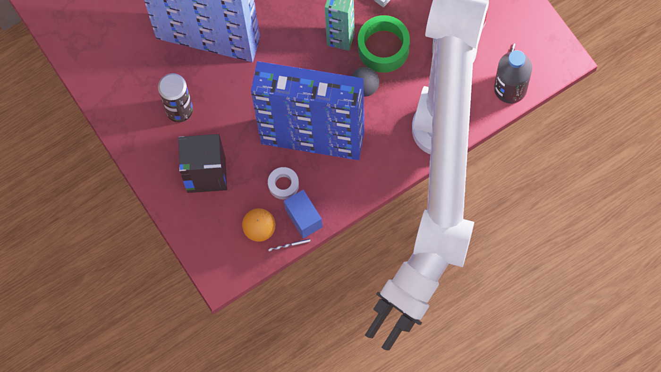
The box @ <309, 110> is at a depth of 3.1 m.
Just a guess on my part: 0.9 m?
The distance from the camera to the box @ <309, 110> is 3.1 m.
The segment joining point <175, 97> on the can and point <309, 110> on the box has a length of 0.3 m.
